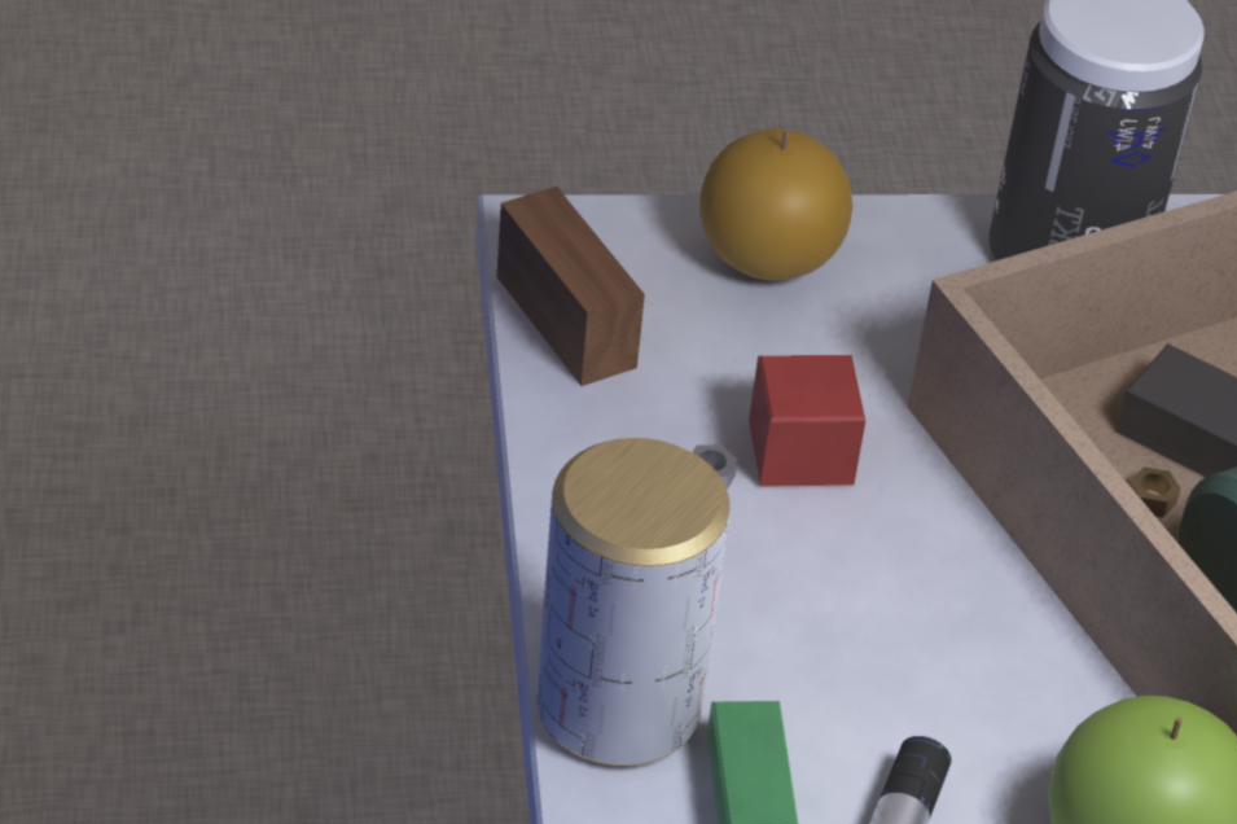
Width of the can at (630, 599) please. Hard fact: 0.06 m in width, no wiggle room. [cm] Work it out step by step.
Physical size = 6.0 cm, as given
No estimate is needed, so the answer is 6.0 cm.
